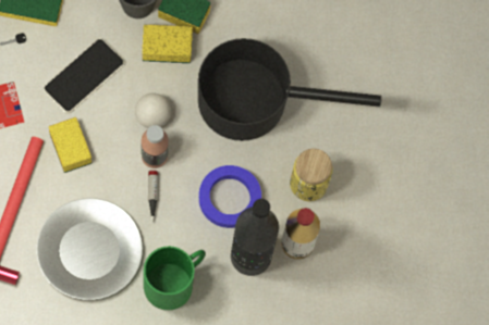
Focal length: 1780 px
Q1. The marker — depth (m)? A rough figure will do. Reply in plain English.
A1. Relative to the camera, the marker sits at a depth of 3.3 m.

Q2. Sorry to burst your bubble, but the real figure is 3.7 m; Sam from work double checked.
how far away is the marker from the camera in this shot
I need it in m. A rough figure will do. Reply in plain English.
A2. The range from the camera to the marker is 3.7 m.

